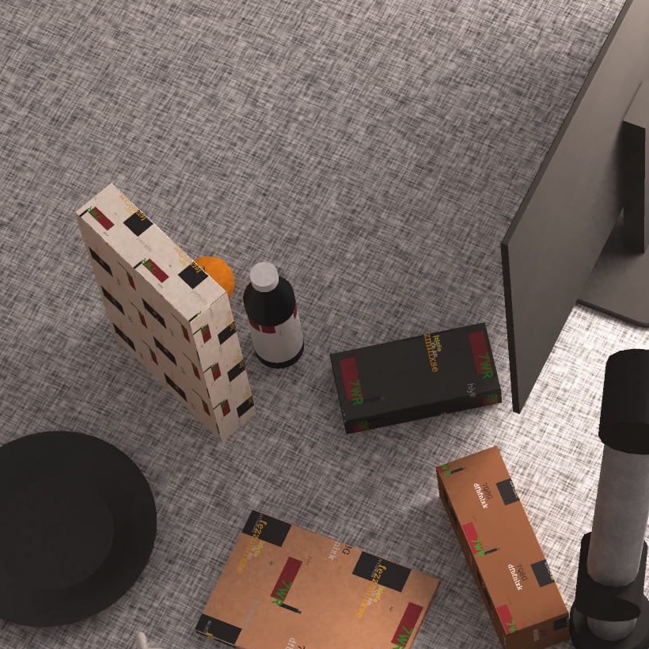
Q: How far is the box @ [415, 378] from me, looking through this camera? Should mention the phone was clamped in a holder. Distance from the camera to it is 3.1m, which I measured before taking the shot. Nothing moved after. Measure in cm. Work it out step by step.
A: Distance from the camera = 310.0 cm (as stated)
Answer: 310.0 cm
